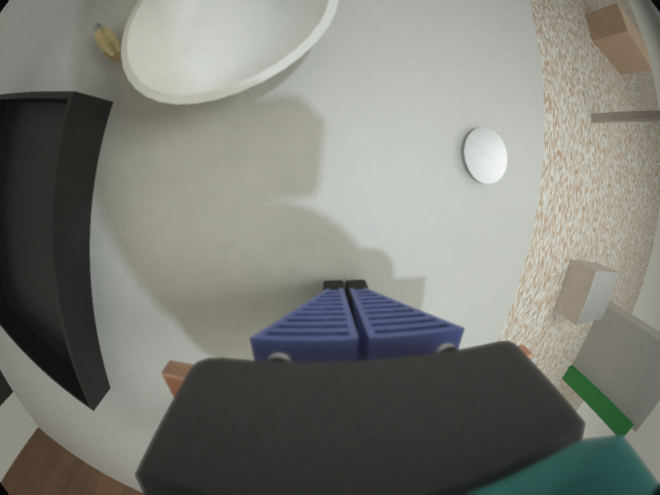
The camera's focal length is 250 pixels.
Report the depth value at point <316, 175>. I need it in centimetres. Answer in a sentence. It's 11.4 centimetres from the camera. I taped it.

Measured from the camera, point <316, 175> is 11.4 centimetres away.

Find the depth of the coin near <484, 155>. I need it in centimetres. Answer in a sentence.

The scene depth at the coin near <484, 155> is 11.3 centimetres.

